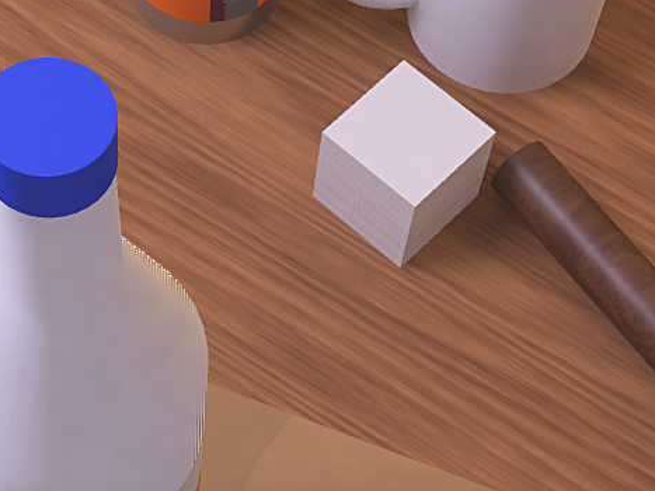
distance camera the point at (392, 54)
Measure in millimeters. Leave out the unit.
808

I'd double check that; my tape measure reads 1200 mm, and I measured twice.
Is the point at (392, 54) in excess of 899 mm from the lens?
Yes.

